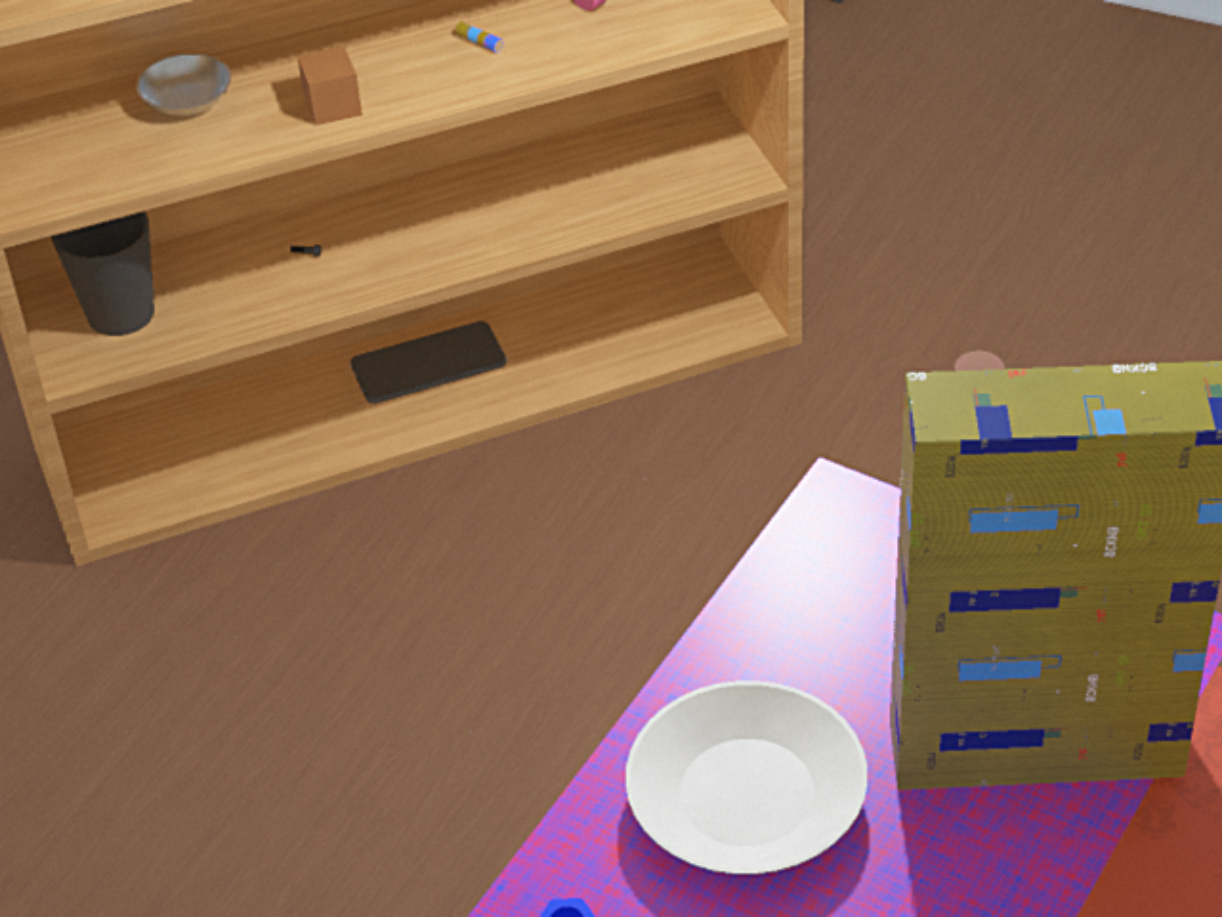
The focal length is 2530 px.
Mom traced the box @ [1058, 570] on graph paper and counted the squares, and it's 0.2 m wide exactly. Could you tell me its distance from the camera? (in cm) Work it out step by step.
True size ≈ 20.0 cm (given)
Opposite edges: (896, 568), (1218, 583)
Size in the image = √((1218 - 896)² + (583 - 568)²) = 322 px
Distance = focal length · true size / size in the image = 2530 · 20.0 / 322 = 157.1 cm
